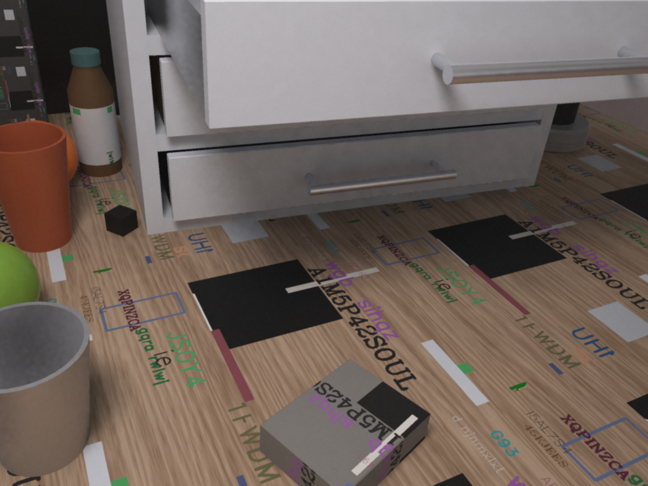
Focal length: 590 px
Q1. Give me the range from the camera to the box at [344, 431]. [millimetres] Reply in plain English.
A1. The range from the camera to the box at [344, 431] is 374 millimetres.

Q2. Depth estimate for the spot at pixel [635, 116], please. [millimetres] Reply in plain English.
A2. The spot at pixel [635, 116] has a depth from the camera of 2985 millimetres.

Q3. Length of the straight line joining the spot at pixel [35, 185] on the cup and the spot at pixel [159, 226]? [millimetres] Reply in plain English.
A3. The spot at pixel [35, 185] on the cup and the spot at pixel [159, 226] are 122 millimetres apart.

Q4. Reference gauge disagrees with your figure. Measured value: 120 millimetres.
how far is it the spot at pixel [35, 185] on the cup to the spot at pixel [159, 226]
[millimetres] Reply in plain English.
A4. The spot at pixel [35, 185] on the cup and the spot at pixel [159, 226] are 120 millimetres apart.

